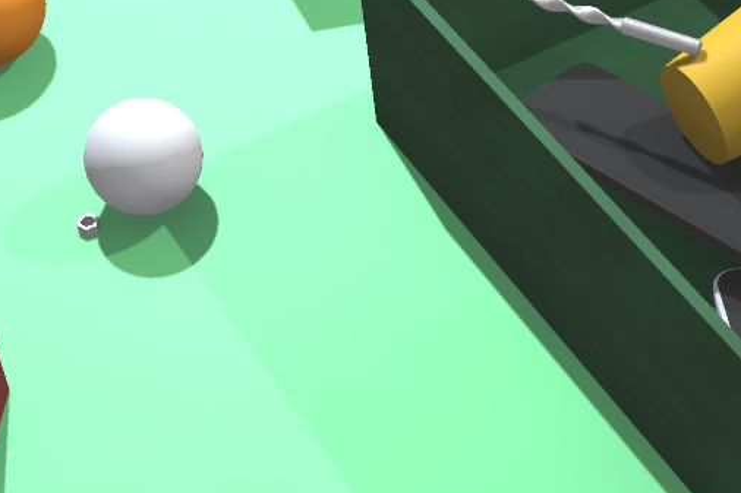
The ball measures 0.055 m across.
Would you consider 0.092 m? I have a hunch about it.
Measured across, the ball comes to 0.055 m.
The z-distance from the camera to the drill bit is 1.032 m.
